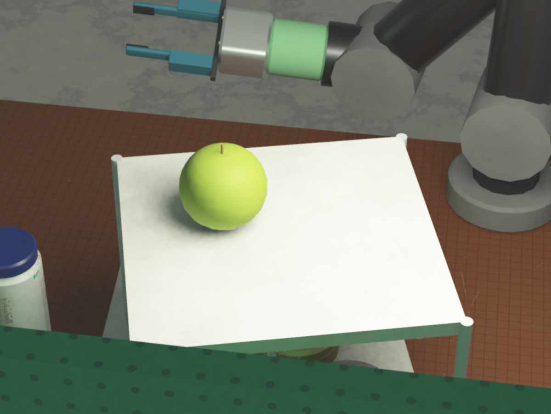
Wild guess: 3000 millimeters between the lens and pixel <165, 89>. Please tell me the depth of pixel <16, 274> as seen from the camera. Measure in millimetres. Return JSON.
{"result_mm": 1257}
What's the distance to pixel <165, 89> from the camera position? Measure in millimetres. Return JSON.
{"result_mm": 3132}
